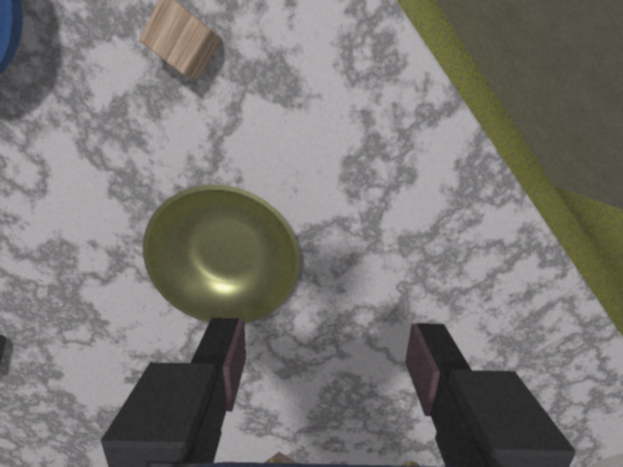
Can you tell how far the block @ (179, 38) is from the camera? Approx. 6.5 in.
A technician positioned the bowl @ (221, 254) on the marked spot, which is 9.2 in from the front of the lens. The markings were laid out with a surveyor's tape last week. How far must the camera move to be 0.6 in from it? 8.6 in.
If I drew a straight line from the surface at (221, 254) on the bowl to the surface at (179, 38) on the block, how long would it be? Approx. 5.2 in.
